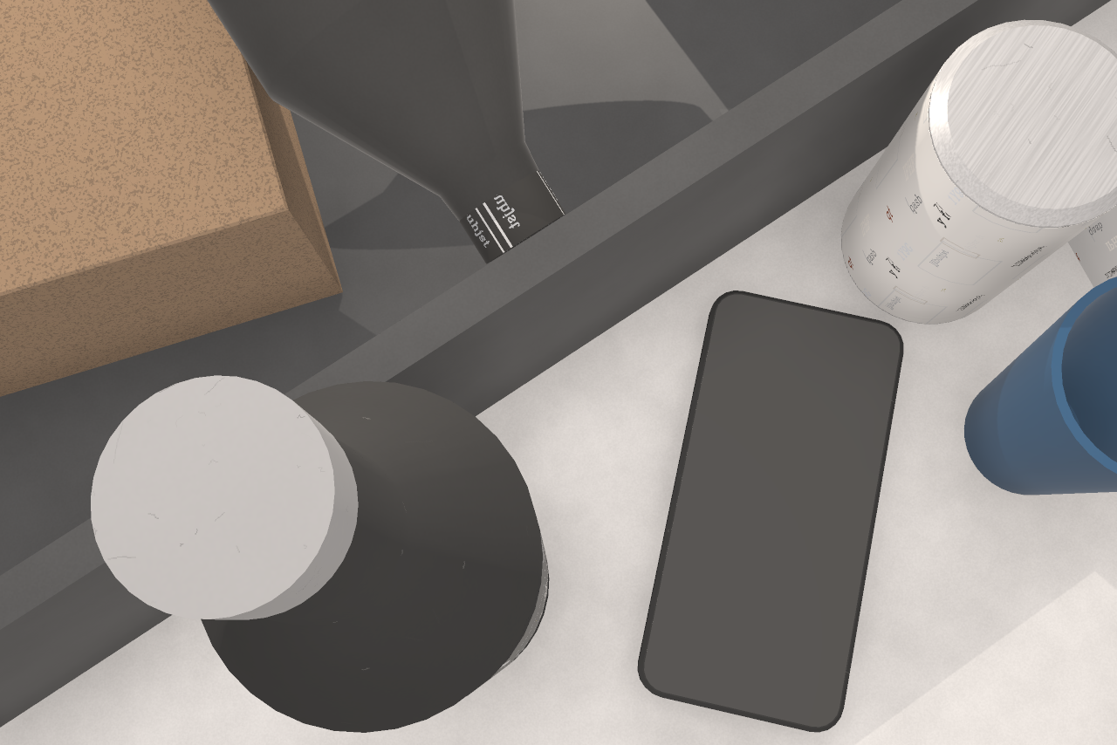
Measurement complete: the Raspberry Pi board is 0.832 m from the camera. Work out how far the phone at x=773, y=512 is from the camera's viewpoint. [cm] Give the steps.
True size: about 15.4 cm
Endpoints: (734, 713), (817, 307)
Size in the image = sqrt((817 - 734)^2 + (713 - 307)^2) = 414 px
Focal length: about 1180 px
Distance = focal length * true size / size in the image = 1180 * 15.4 / 414 = 43.9 cm
